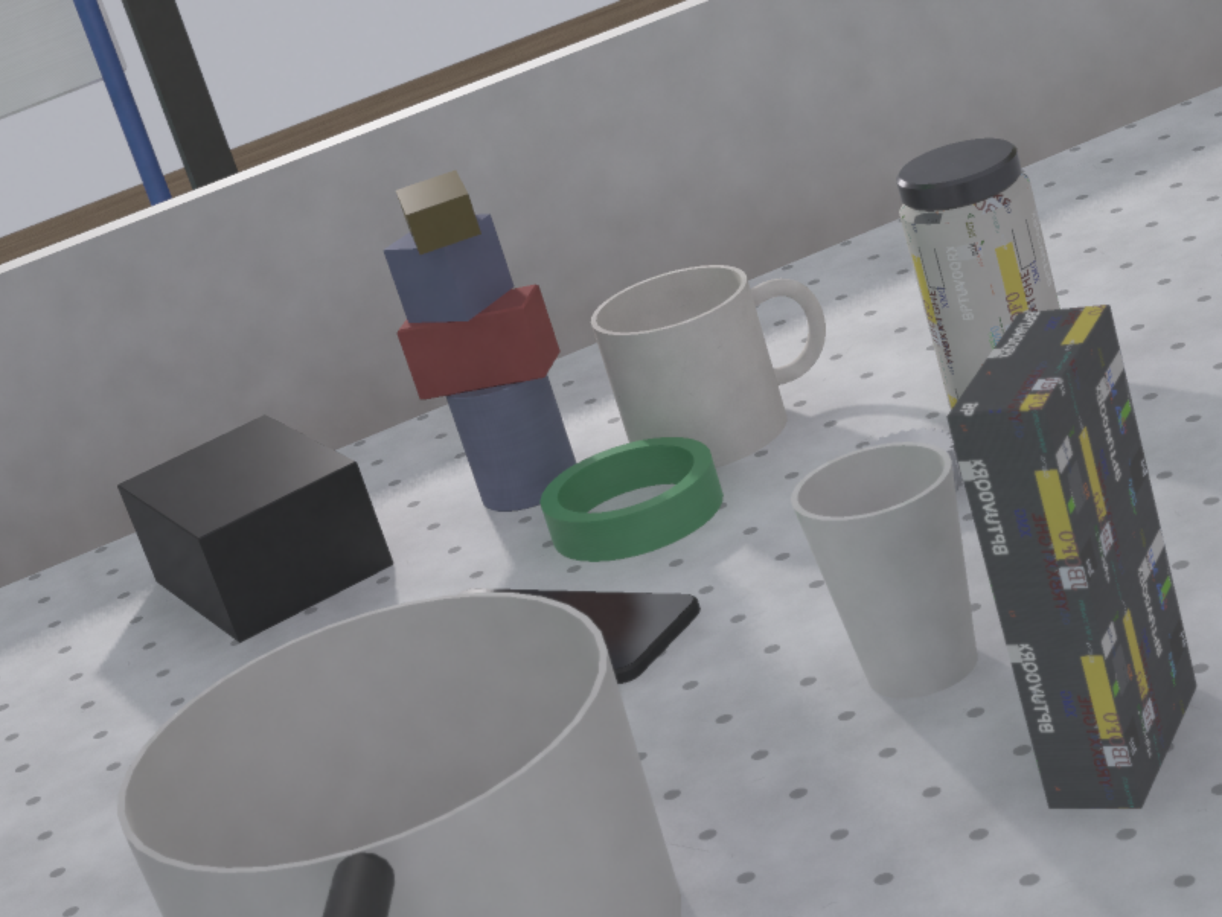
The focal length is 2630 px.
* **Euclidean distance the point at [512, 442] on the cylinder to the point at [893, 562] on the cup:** 0.38 meters.
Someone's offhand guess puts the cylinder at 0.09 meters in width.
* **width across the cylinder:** 0.06 meters.
